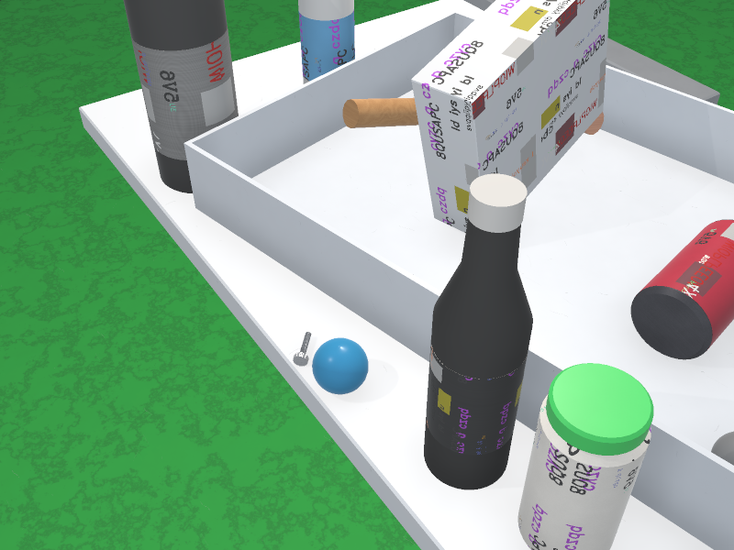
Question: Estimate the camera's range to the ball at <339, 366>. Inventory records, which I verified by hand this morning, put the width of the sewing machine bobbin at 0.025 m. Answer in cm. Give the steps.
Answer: Physical size ≈ 4.2 cm
Opposite edges: (312, 365), (368, 365)
Apparent size = 368 - 312 = 56 px
Focal length ≈ 810 px
Distance from the camera = focal length * physical size / apparent size = 810 * 4.2 / 56 = 60.8 cm
